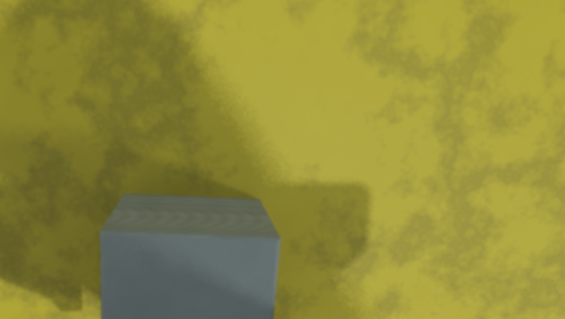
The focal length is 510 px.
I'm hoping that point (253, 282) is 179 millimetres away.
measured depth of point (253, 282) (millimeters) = 116
